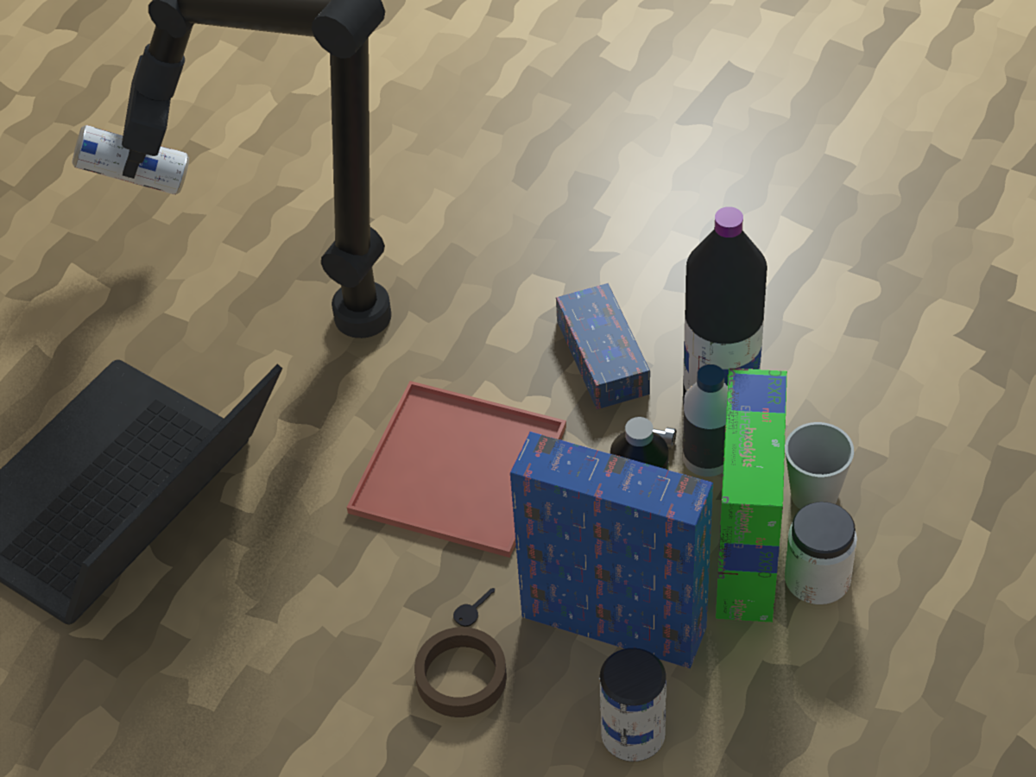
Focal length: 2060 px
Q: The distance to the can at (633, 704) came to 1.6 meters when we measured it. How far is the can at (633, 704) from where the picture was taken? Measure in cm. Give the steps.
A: Distance ≈ 160.0 cm (from the question)
No estimate is needed, so the answer is 160.0 cm.
